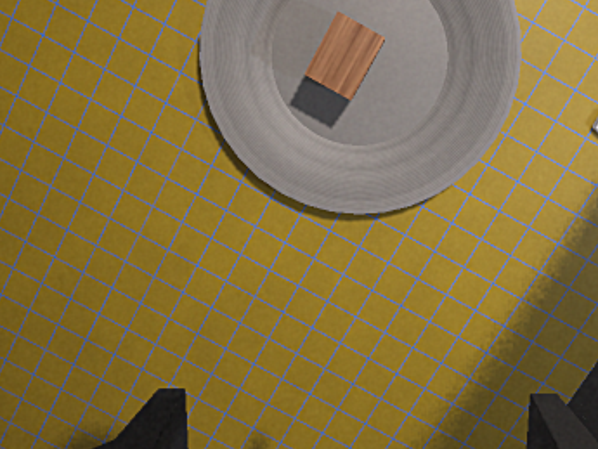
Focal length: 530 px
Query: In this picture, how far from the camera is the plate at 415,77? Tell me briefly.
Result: Somewhere near 34.6 centimetres.
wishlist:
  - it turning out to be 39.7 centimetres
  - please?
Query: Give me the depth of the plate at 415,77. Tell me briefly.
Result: Roughly 34.6 centimetres.
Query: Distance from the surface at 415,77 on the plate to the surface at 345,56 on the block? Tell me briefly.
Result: Close to 6.5 centimetres.
